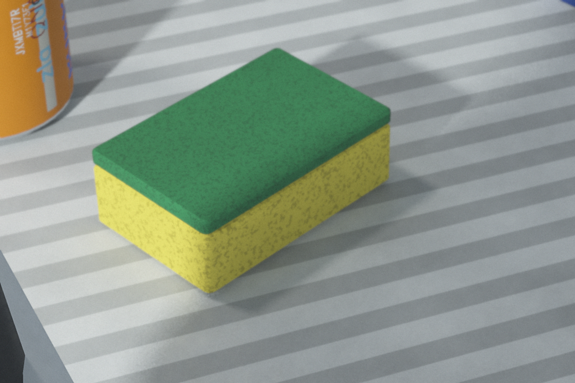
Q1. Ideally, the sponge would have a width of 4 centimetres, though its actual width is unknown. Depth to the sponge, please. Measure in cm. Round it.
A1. 56

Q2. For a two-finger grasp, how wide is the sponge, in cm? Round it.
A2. 6

